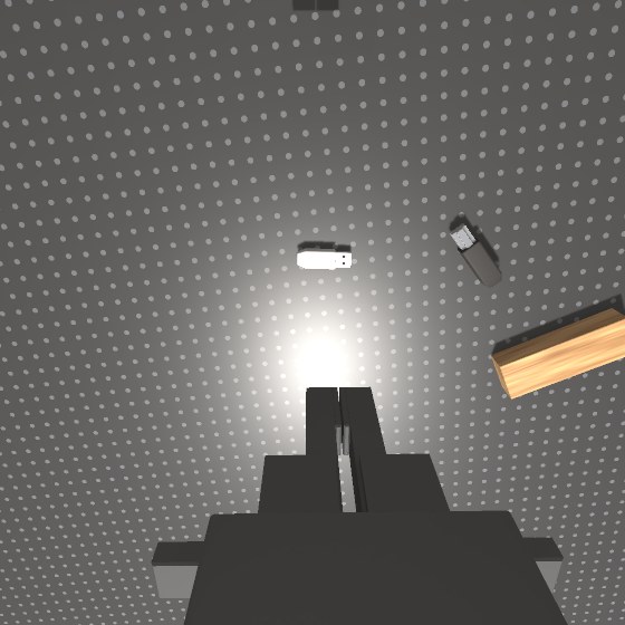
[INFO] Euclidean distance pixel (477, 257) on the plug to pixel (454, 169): 7 cm
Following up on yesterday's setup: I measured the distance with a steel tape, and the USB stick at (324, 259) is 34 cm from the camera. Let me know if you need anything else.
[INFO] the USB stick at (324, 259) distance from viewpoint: 34 cm
